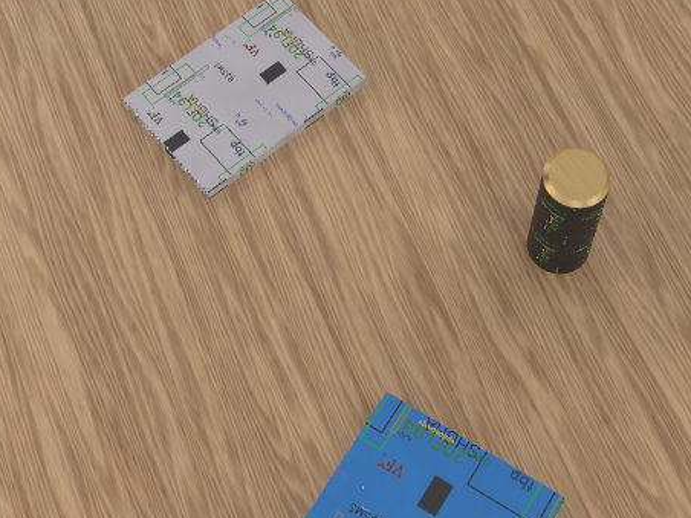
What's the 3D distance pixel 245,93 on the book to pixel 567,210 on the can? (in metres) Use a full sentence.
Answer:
The straight-line distance between pixel 245,93 on the book and pixel 567,210 on the can is 0.33m.
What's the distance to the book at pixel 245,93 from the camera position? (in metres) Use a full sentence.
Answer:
In camera coordinates, the book at pixel 245,93 has a depth of 1.39m.
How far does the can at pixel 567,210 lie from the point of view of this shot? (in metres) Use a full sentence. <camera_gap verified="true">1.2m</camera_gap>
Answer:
The z-distance from the camera to the can at pixel 567,210 is 1.2m.
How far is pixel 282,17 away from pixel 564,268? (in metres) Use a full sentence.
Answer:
Taking depth into account, pixel 282,17 and pixel 564,268 are 0.34m apart.
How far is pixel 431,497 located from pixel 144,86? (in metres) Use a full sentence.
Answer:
Pixel 431,497 and pixel 144,86 are 0.44m apart.
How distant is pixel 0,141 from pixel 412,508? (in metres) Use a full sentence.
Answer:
Measured point to point, pixel 412,508 and pixel 0,141 are 0.48m apart.
